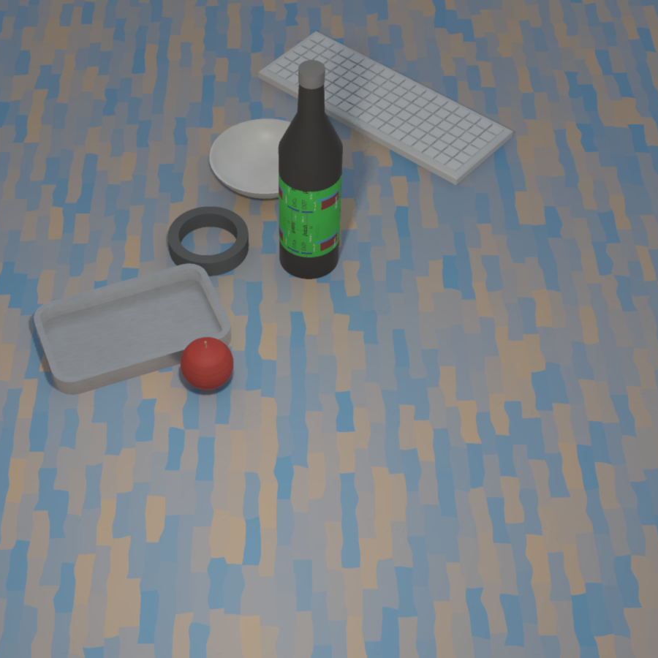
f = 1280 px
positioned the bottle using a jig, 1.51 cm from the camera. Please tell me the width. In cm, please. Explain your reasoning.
1.51 cm can't be right, so I'll go by the picture.
Depth ≈ 150.9 cm
Endpoints: (278, 169), (341, 169)
Apparent span = 341 - 278 = 63 px
Actual span = depth × apparent span / focal length = 150.9 × 63 / 1280 = 7.4 cm
